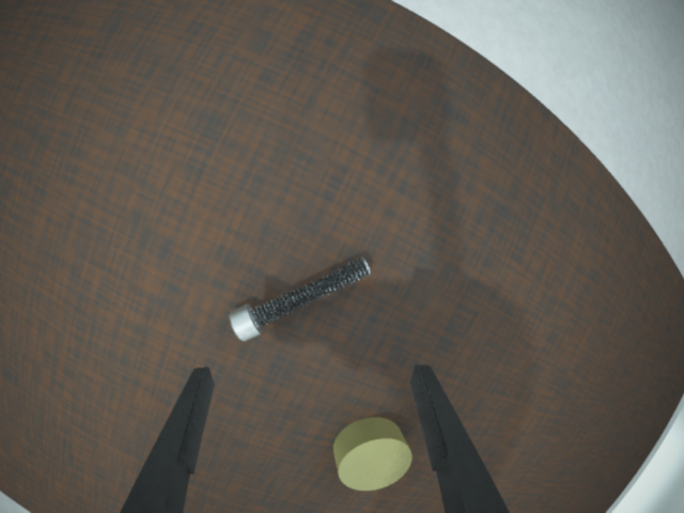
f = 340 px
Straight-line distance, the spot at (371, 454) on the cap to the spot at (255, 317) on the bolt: 11.7 cm.
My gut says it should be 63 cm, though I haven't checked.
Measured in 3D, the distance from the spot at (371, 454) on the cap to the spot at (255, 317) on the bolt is 11.7 cm.
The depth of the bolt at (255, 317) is 17.6 cm.
